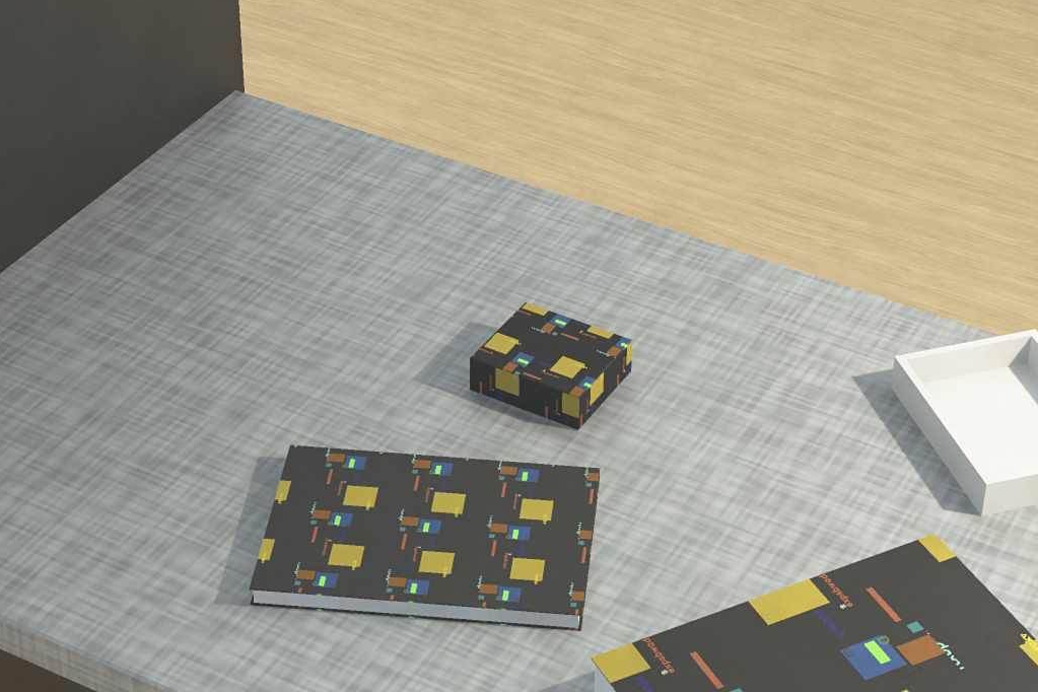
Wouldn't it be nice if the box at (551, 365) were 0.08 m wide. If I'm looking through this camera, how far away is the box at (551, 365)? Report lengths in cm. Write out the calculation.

Physical size: about 9.1 cm
Edge pixels: (487, 341), (614, 388)
Size in pixels = sqrt((614 - 487)^2 + (388 - 341)^2) = 135 px
Focal length: about 2460 px
Depth = focal length * physical size / size in pixels = 2460 * 9.1 / 135 = 165.8 cm
